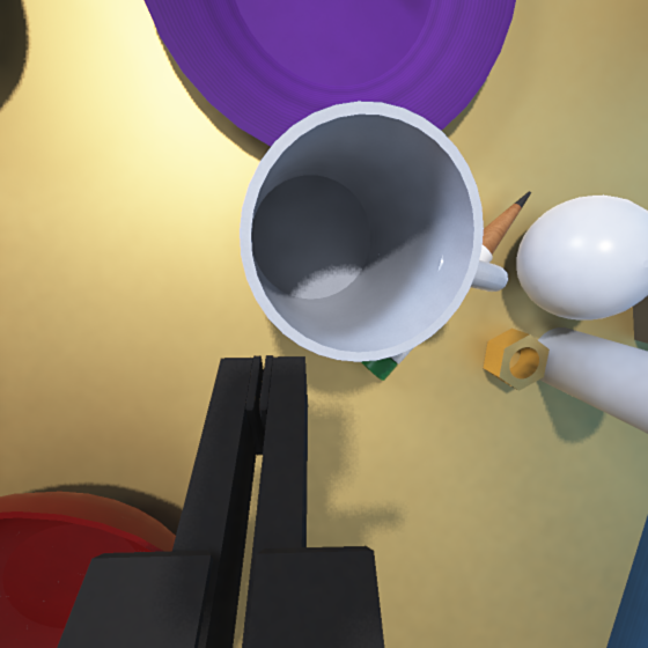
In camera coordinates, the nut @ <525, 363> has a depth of 9.6 inches.
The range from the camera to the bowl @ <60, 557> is 8.6 inches.
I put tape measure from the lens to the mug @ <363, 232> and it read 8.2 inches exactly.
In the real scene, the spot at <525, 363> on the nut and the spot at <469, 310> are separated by 2.1 inches, point to point.
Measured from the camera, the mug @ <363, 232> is 8.2 inches away.
